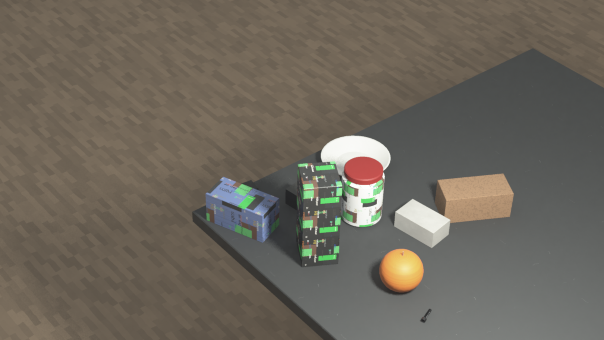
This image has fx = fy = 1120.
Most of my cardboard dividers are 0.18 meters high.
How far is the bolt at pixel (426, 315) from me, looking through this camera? 2.05 meters.
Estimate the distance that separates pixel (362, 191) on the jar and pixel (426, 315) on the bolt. 0.28 meters.
